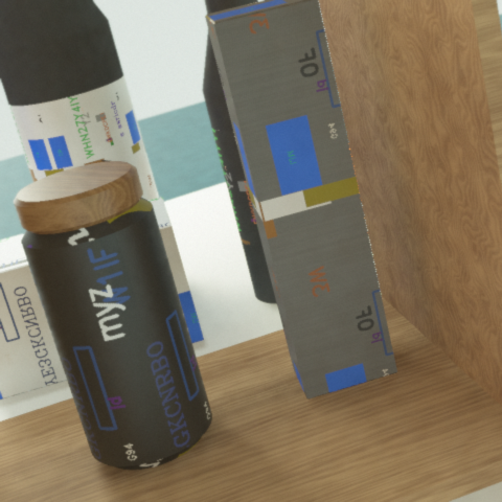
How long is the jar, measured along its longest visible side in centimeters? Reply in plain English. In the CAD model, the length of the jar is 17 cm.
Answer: It's 17 cm long.
